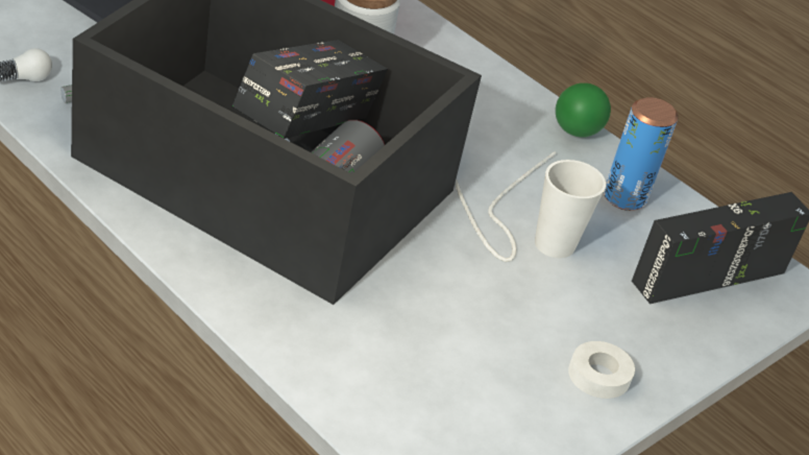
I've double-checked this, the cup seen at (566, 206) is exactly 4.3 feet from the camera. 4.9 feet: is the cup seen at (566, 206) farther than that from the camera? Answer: No
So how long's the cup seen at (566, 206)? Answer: Approx. 0.3 feet
